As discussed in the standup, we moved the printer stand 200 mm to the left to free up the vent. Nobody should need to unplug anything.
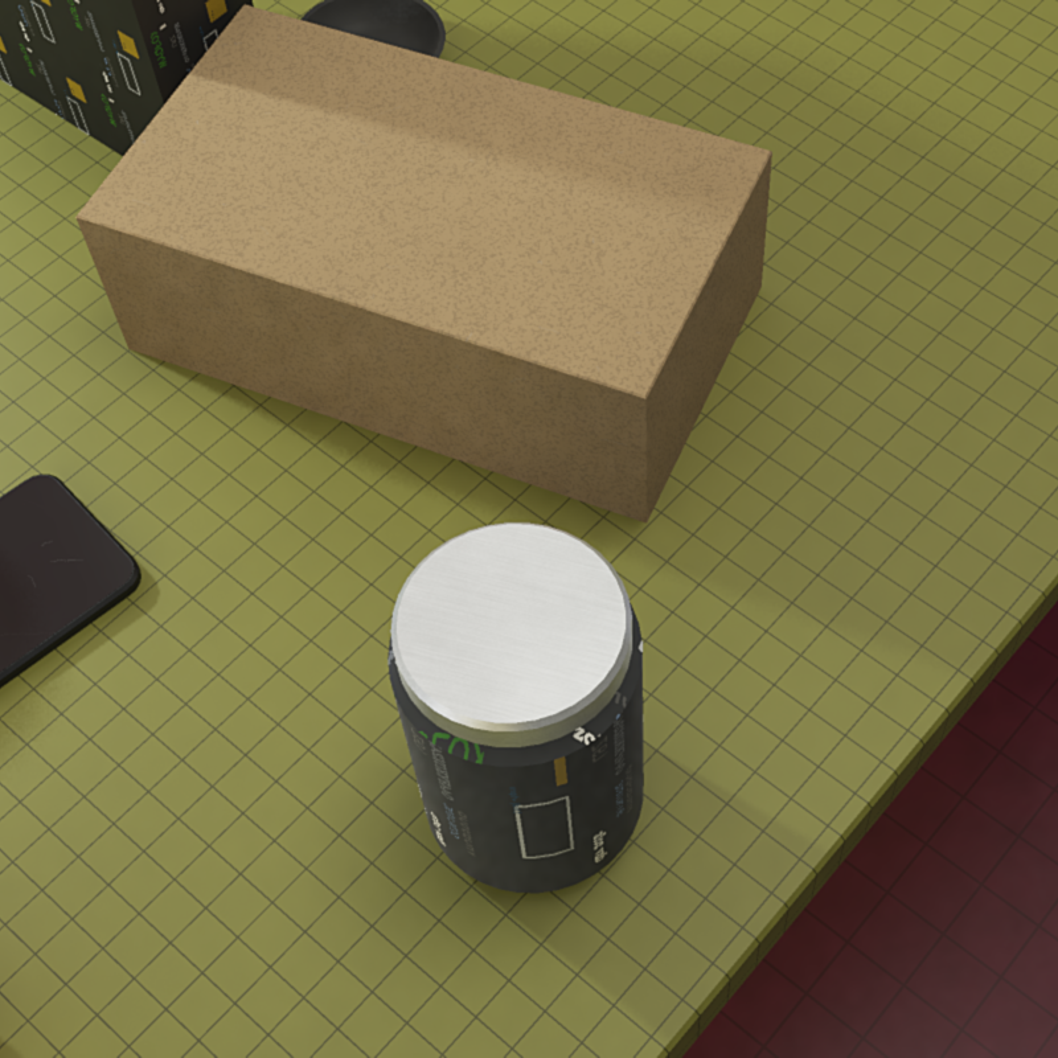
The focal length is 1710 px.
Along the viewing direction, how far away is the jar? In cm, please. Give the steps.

True size ≈ 7.9 cm
Endpoints: (399, 709), (642, 705)
Size in pixels = √((642 − 399)² + (709 − 705)²) = 243 px
Distance from the camera = focal length × true size ÷ size in pixels = 1710 × 7.9 ÷ 243 = 55.6 cm
